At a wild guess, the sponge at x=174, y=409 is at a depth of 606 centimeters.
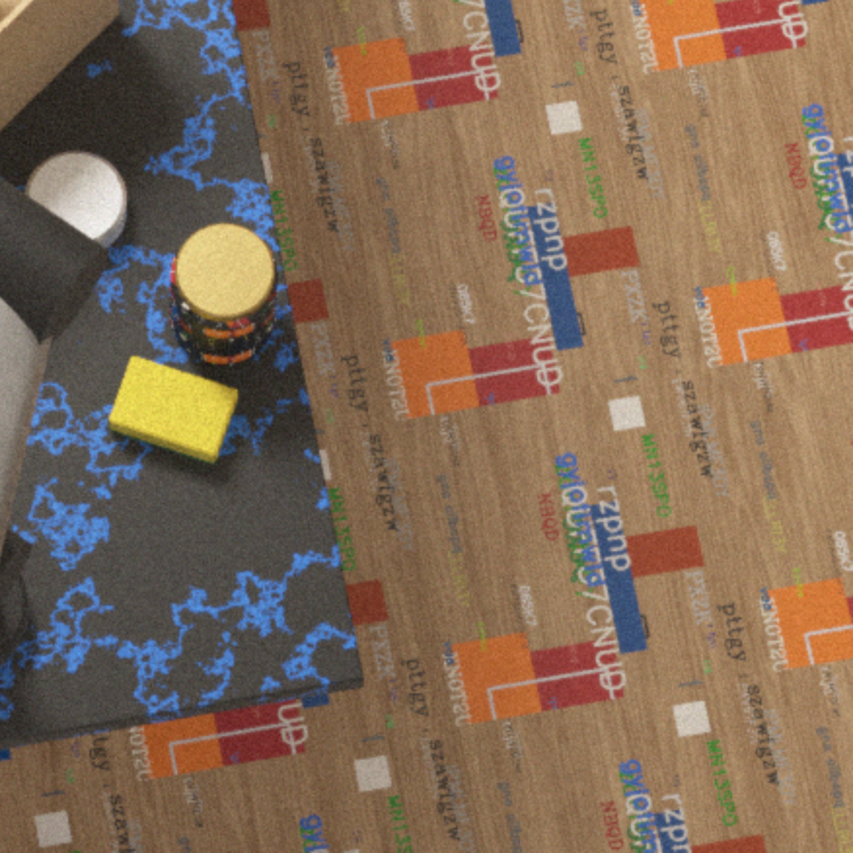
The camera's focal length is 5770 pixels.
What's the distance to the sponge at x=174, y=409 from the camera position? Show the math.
Real size ≈ 6.5 cm
Opposite edges: (161, 446), (185, 372)
Apparent size = sqrt((185 - 161)^2 + (446 - 372)^2) = 78 px
Depth = focal length * real size / apparent size = 5770 * 6.5 / 78 = 480.8 cm
